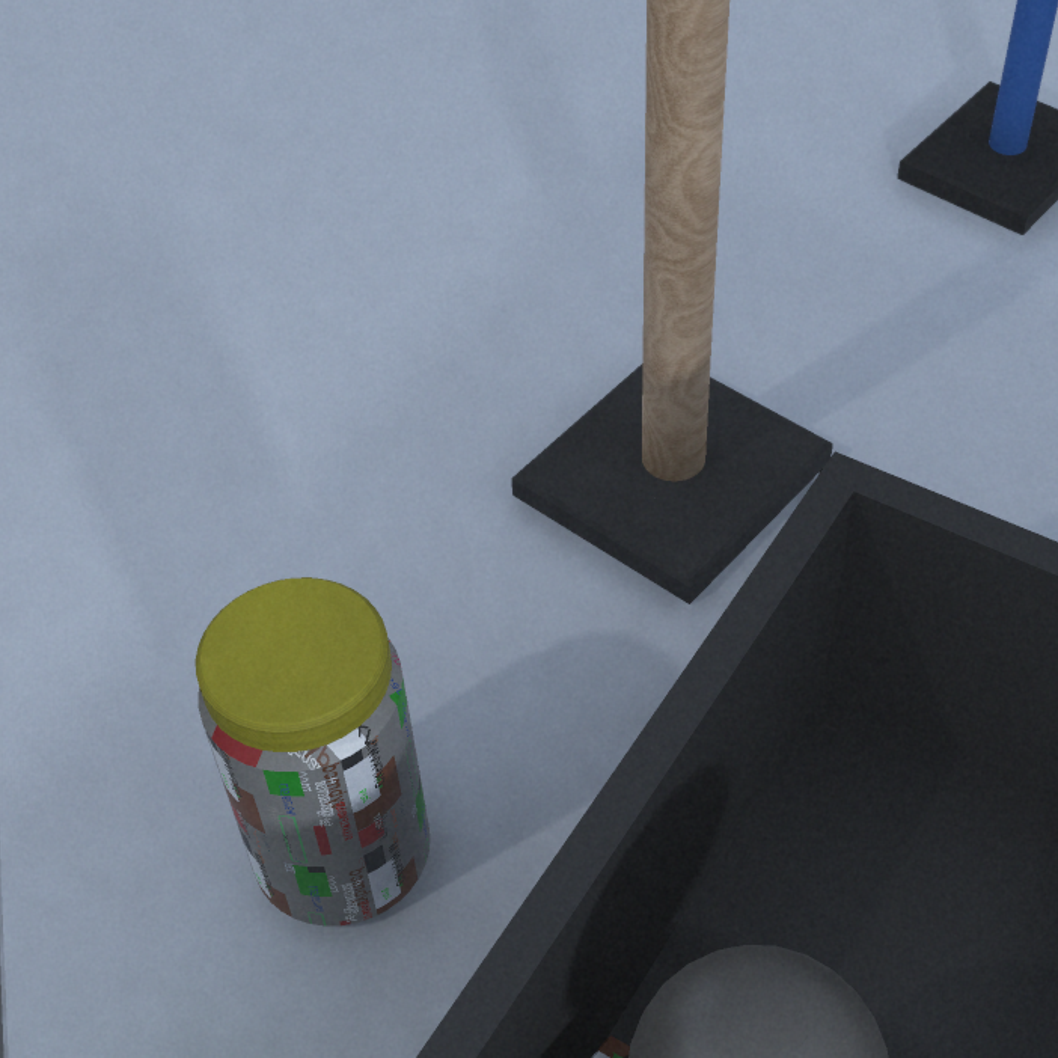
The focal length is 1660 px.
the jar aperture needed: 2.4 in
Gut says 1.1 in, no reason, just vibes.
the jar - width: 2.4 in
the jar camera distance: 20.1 in
